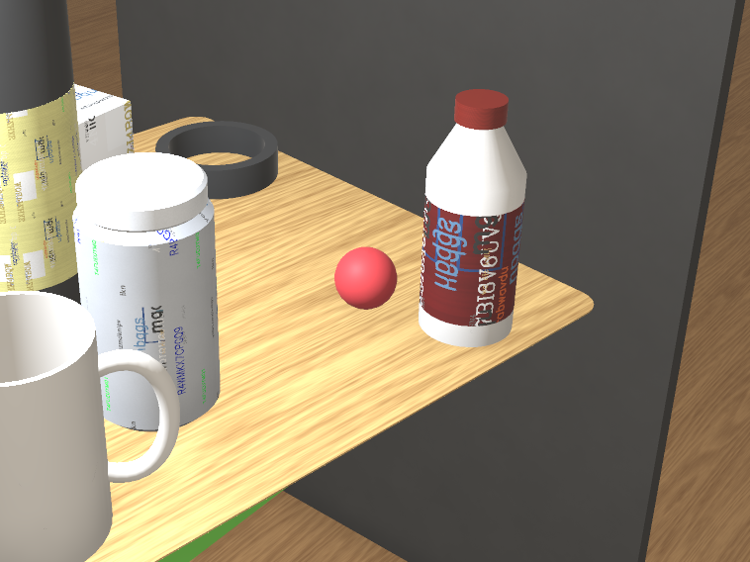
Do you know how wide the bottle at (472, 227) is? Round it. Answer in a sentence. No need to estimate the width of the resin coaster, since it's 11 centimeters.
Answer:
The bottle at (472, 227) measures 6 centimeters across.
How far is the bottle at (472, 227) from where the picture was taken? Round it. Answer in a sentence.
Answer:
The camera is separated from the bottle at (472, 227) by 70 centimeters.
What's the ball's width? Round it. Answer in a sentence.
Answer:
For the ball, the width is 4 centimeters.
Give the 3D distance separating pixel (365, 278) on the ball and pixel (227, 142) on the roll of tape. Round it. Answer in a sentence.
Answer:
From pixel (365, 278) on the ball to pixel (227, 142) on the roll of tape it is 27 centimeters.
